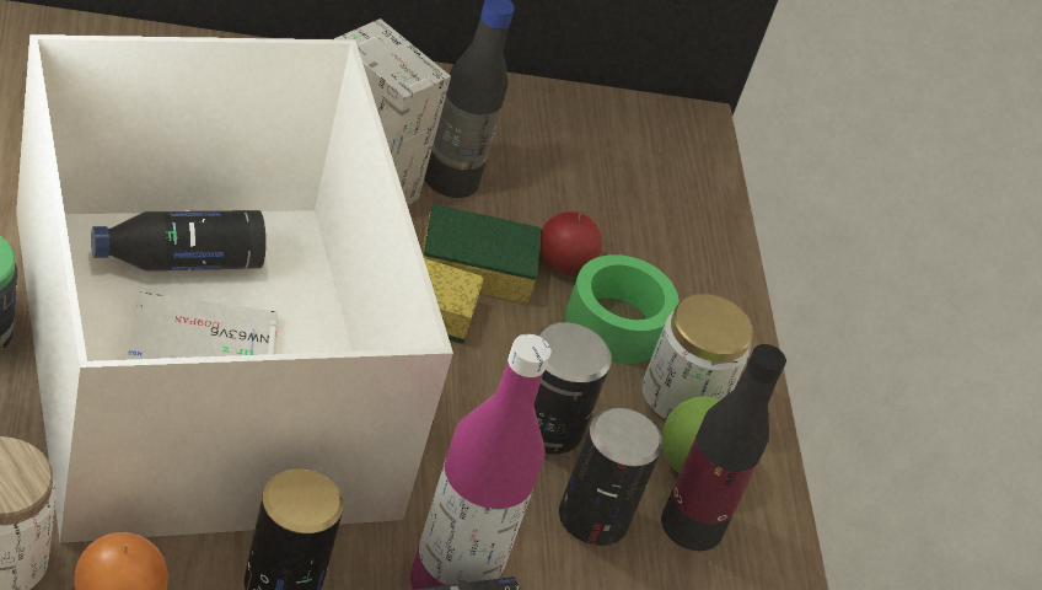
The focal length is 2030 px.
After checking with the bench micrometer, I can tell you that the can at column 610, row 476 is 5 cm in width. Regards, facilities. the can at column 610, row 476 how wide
The answer is 5 cm.
